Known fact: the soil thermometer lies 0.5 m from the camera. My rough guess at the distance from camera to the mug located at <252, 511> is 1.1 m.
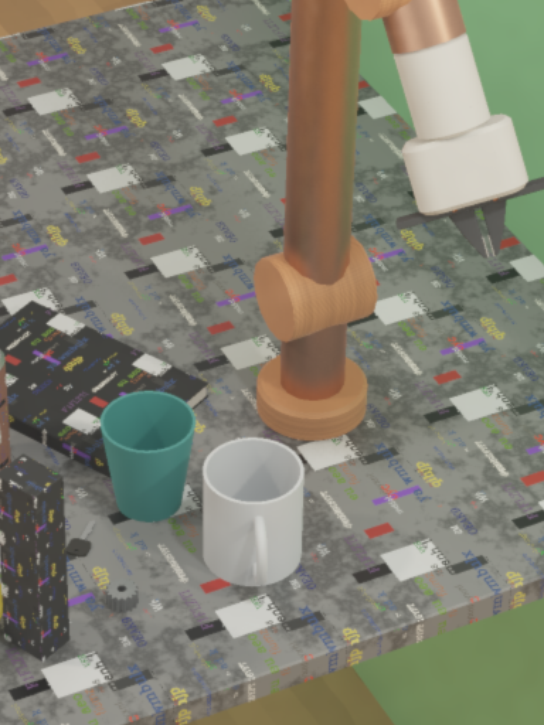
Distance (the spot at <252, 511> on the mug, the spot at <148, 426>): 0.2 m
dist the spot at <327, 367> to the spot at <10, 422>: 0.3 m
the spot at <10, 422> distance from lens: 2.6 m
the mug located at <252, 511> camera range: 2.4 m
